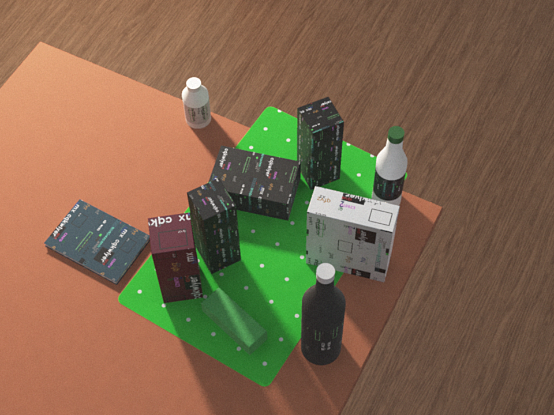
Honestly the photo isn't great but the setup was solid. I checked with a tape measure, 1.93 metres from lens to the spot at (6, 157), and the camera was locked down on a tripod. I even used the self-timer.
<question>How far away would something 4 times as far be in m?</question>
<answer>7.72</answer>
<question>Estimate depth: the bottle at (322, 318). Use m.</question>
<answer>1.54</answer>
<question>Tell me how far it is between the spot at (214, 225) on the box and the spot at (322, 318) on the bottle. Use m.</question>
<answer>0.26</answer>
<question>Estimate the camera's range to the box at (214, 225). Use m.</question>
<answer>1.65</answer>
